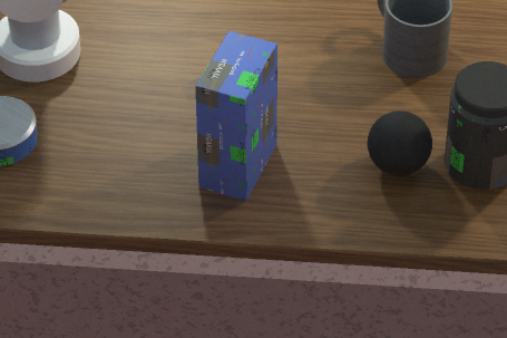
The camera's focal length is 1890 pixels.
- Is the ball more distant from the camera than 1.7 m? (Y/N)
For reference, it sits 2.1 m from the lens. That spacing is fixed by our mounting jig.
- Y
